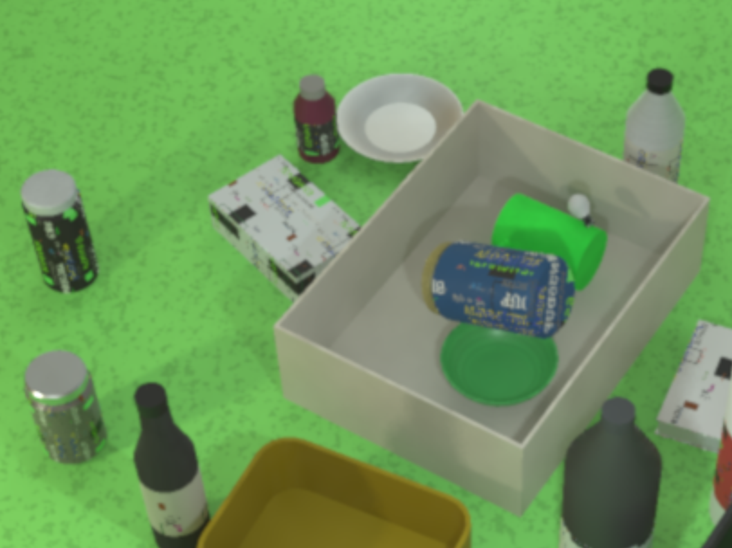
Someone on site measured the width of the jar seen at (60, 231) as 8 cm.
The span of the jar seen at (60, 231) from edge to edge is 8 cm.
